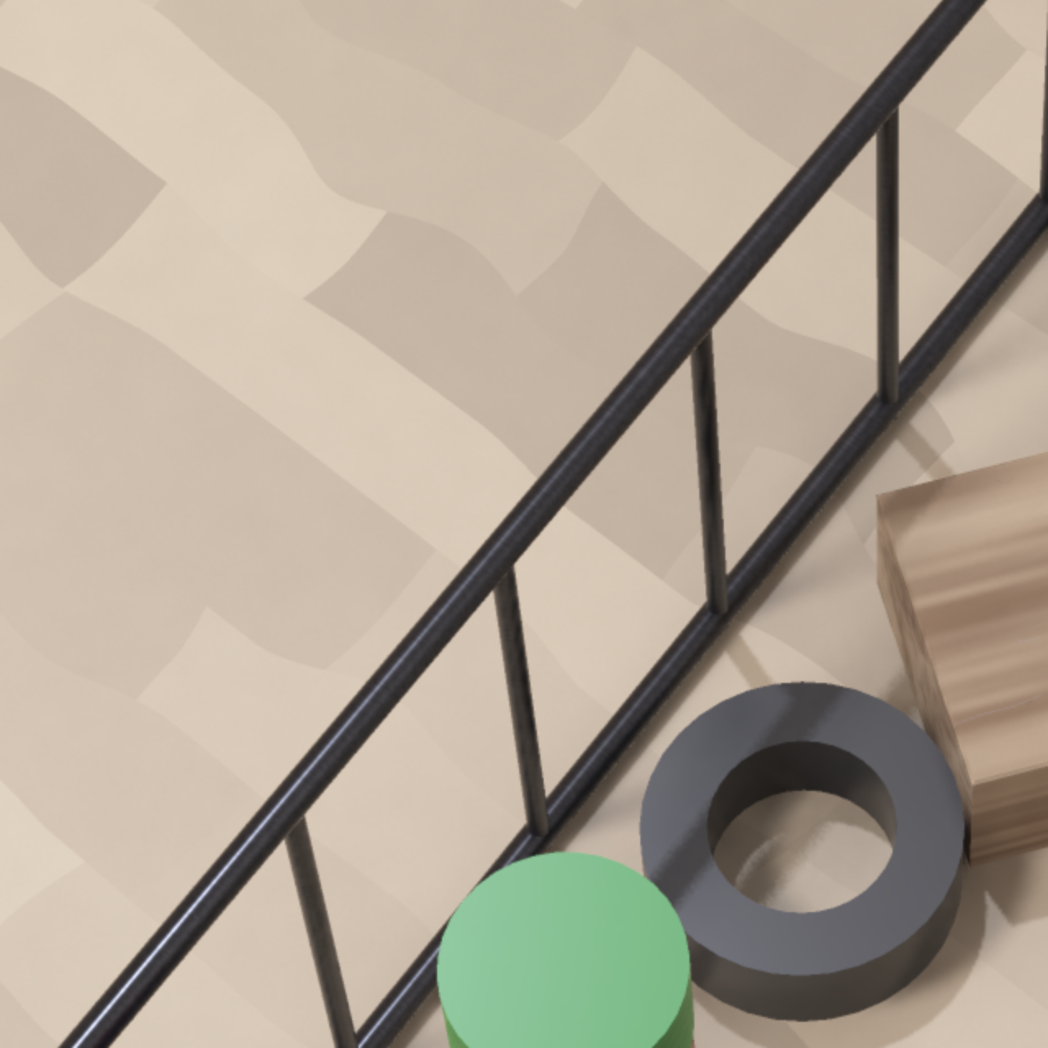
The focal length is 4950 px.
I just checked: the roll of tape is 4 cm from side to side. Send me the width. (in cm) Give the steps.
Real span = 4.0 cm (from the question)
There's nothing to calculate: the width is 4.0 cm.
